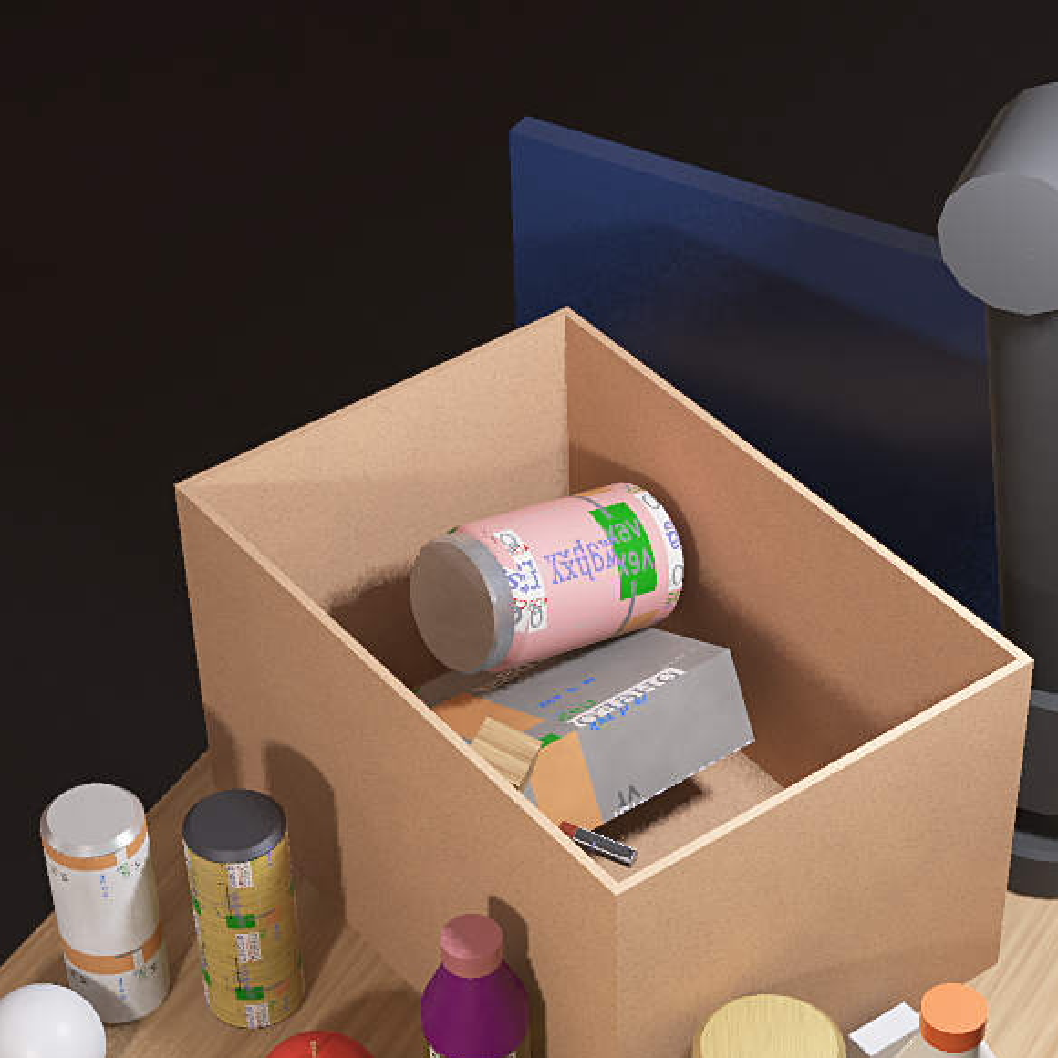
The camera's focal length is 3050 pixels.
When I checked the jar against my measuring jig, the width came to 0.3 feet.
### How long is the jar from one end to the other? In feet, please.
About 0.6 feet

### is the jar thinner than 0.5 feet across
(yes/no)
Yes

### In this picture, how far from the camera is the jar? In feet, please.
About 6.1 feet

